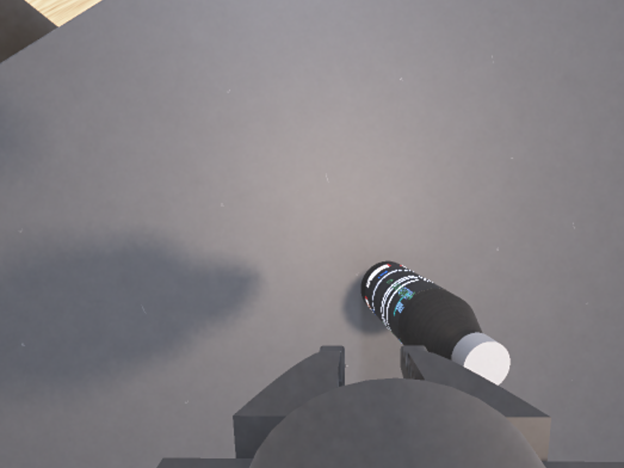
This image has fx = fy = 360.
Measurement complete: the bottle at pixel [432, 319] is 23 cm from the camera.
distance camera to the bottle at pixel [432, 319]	23 cm
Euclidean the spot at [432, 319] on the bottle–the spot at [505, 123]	24.3 cm
